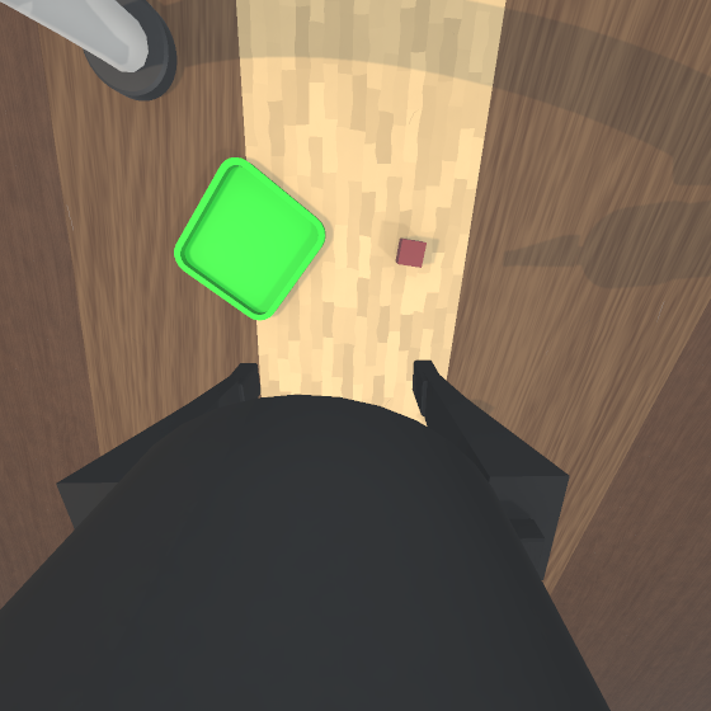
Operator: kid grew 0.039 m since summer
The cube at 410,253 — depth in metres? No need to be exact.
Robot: approximately 0.41 m
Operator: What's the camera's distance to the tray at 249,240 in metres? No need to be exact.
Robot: approximately 0.43 m
